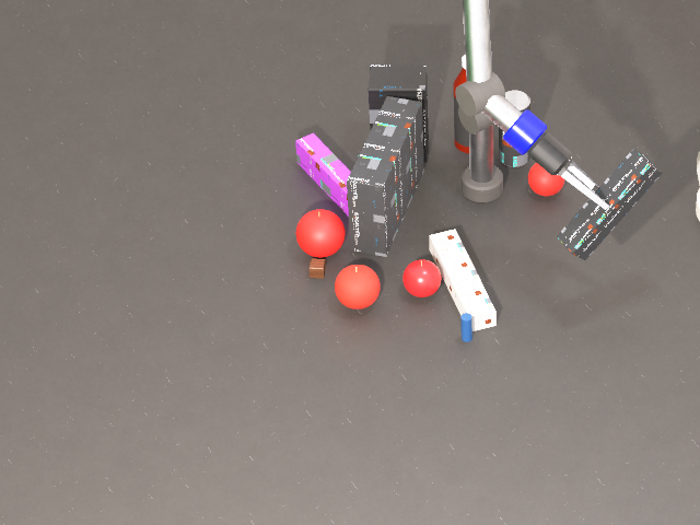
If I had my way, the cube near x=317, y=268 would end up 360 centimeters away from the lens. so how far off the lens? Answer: 396 centimeters from the camera.
